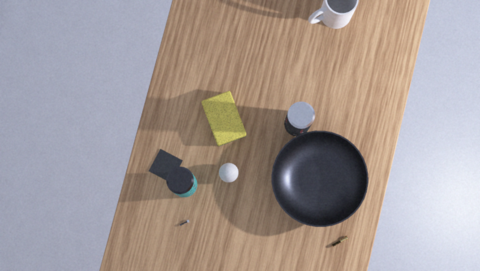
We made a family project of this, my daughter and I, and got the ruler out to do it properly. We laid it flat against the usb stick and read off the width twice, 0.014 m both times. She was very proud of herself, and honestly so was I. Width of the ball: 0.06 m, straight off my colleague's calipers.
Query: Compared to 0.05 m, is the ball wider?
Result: yes
